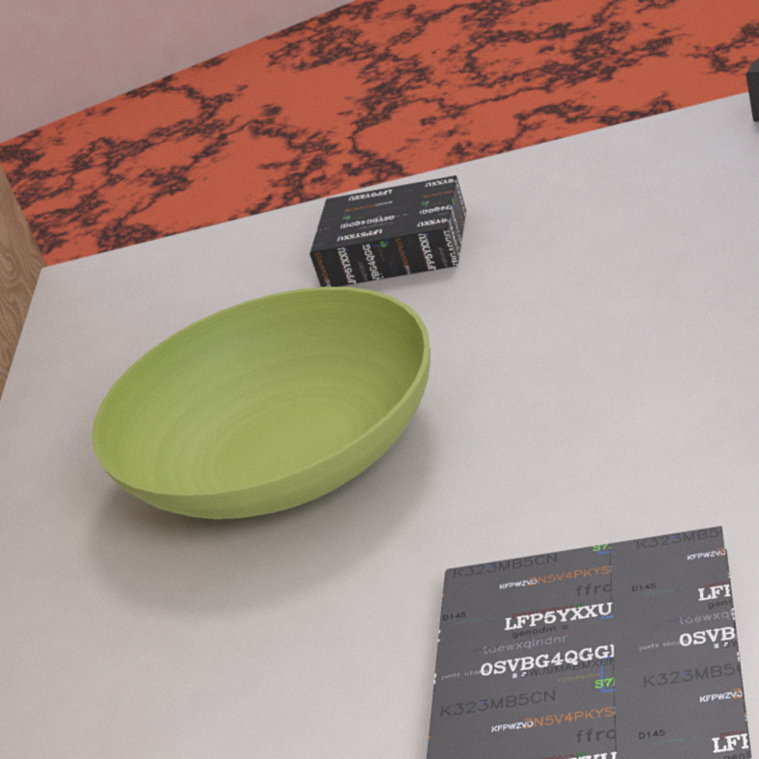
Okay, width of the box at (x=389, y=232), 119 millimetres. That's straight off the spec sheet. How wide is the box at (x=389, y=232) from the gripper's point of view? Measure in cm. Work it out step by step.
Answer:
True span = 11.9 cm (as stated)
There's nothing to calculate: the width is 11.9 cm.
